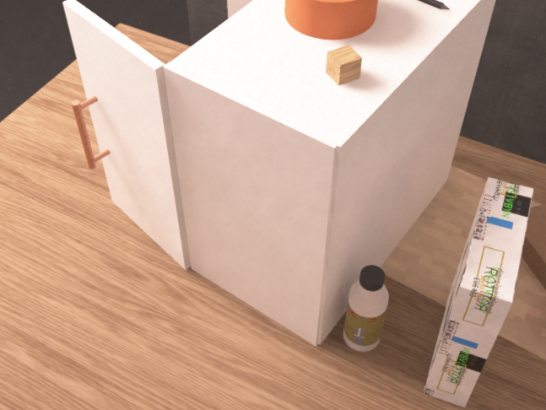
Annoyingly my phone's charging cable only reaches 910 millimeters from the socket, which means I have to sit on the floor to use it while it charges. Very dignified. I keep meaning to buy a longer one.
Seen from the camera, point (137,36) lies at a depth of 1413 millimeters.
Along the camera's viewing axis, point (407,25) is 800 millimeters out.
